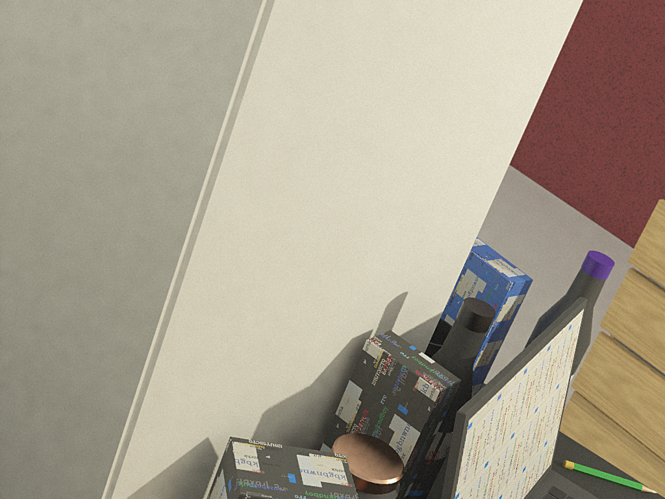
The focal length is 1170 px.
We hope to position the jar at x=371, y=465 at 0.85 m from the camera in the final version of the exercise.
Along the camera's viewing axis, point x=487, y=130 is 0.992 m out.
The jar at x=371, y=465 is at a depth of 0.924 m.
